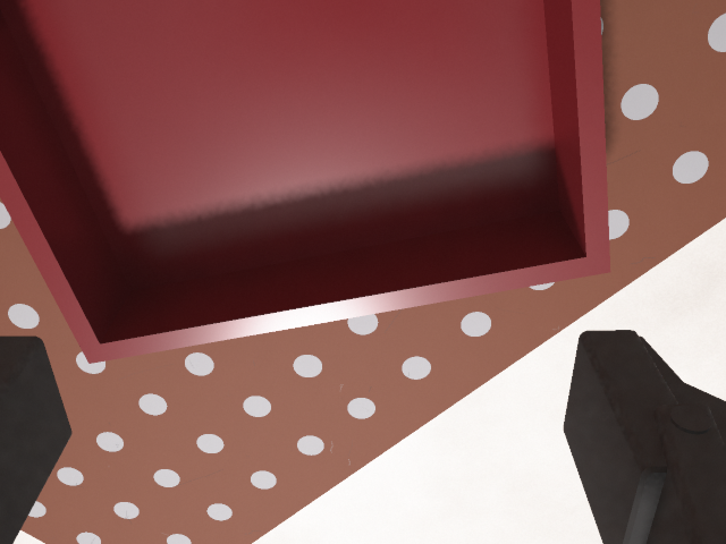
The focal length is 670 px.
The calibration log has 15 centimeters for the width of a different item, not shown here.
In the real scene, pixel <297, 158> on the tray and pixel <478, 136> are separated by 5.8 centimeters, point to point.
